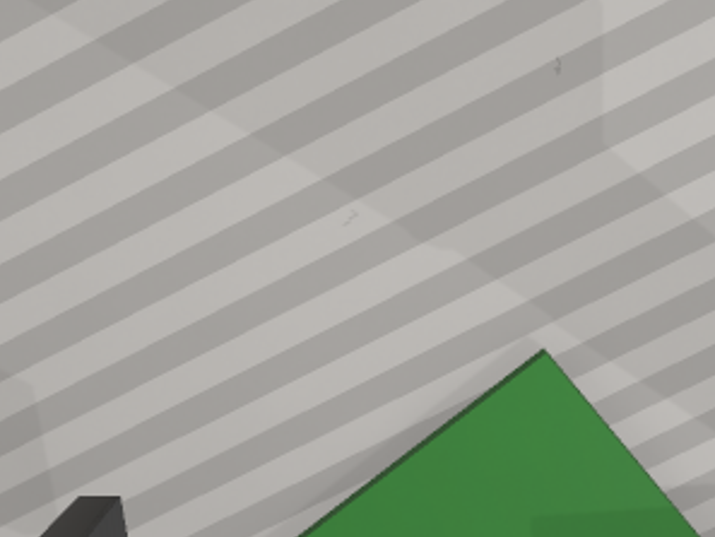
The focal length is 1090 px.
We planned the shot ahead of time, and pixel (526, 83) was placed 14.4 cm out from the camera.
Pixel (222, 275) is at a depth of 15.3 cm.
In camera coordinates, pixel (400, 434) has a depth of 15.7 cm.
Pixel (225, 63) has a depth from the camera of 14.6 cm.
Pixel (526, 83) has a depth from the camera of 14.4 cm.
